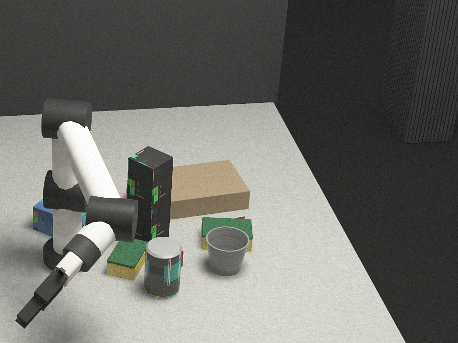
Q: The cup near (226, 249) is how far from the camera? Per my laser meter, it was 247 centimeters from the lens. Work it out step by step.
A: Distance from the camera ≈ 247.0 cm (given)
No estimate is needed, so the answer is 247.0 cm.
